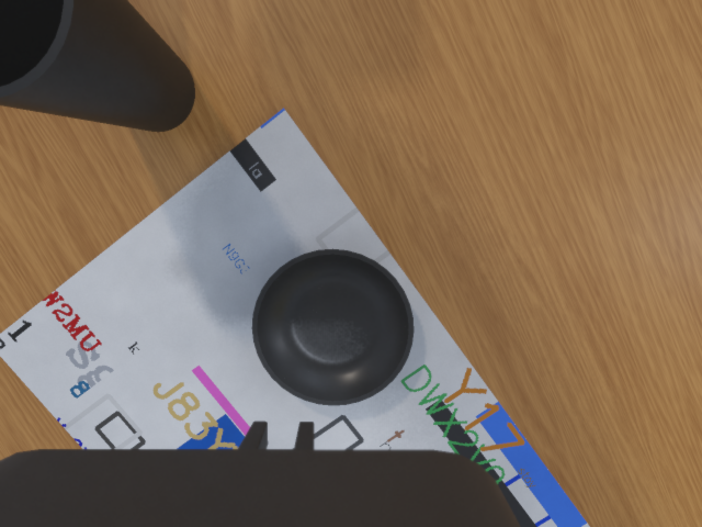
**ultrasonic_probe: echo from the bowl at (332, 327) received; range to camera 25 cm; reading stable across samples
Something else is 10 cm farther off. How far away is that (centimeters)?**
35 cm

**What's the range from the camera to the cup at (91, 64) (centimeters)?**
14 cm

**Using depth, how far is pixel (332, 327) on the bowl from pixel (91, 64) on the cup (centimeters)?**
17.4 cm

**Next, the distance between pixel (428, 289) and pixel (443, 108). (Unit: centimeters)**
10.8 cm

